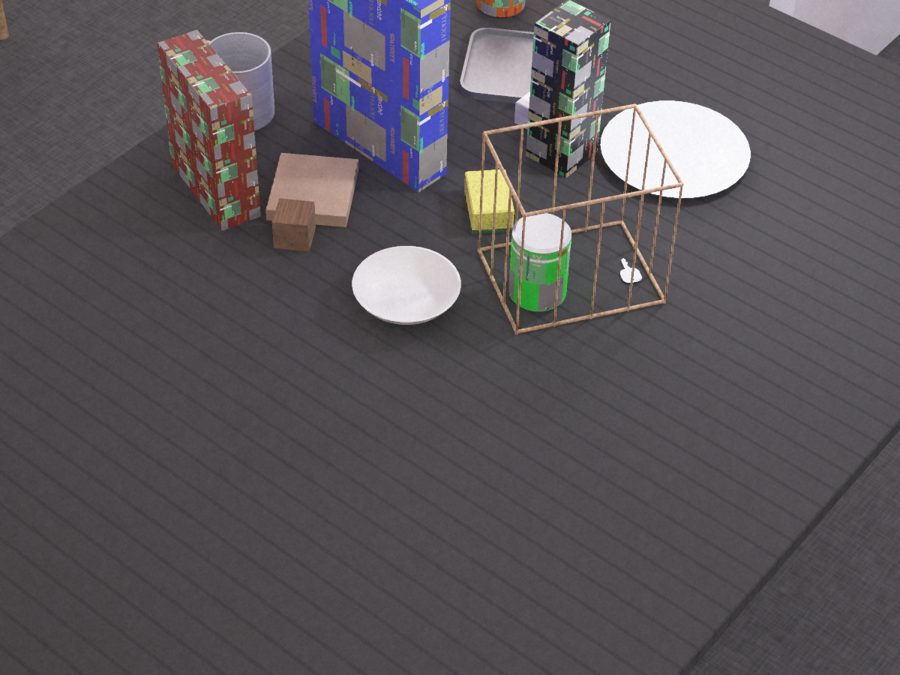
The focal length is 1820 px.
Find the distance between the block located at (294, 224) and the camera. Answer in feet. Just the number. 7.7
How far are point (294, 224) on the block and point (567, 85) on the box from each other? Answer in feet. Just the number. 1.3
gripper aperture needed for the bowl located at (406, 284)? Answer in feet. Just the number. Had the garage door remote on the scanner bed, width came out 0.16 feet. 0.4
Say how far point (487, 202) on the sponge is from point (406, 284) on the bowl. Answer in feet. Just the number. 0.5
